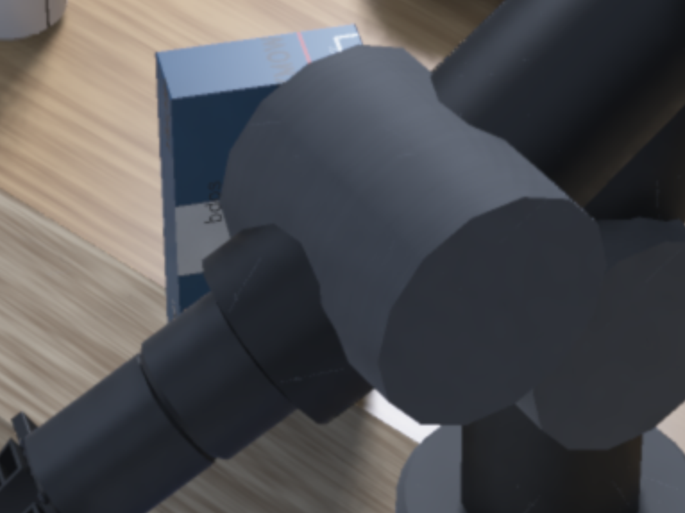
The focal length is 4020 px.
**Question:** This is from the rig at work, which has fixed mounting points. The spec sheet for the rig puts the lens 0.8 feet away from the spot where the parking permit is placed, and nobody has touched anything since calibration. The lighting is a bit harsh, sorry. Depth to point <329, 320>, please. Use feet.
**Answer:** 4.9

